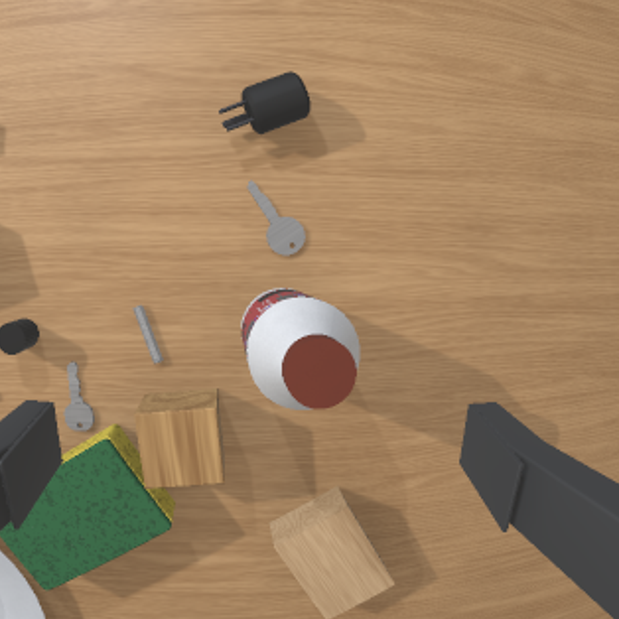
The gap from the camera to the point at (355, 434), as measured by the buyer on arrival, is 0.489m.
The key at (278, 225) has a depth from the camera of 0.456m.
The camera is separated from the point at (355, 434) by 0.489m.
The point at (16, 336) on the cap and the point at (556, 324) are 0.511m apart.
